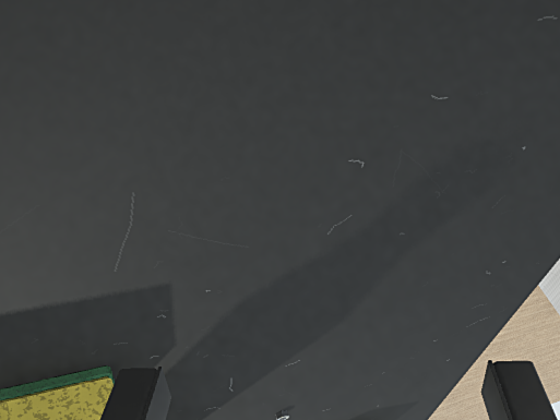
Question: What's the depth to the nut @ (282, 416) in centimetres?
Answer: 42.2

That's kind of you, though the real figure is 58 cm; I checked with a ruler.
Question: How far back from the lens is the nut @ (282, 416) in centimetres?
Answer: 58

